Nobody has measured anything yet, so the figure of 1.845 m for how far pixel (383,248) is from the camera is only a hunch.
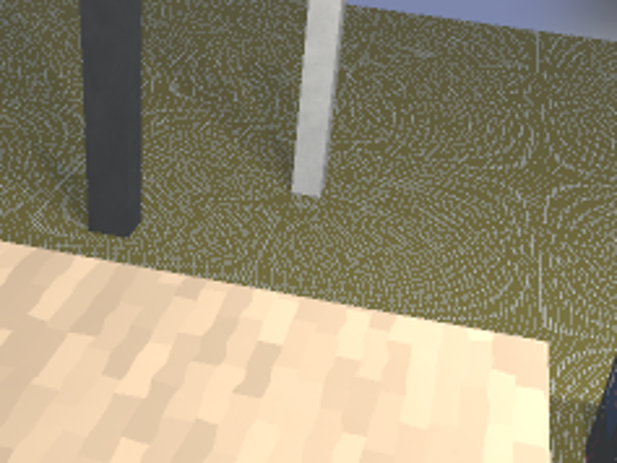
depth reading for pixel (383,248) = 2.626 m
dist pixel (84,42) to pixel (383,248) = 0.94 m
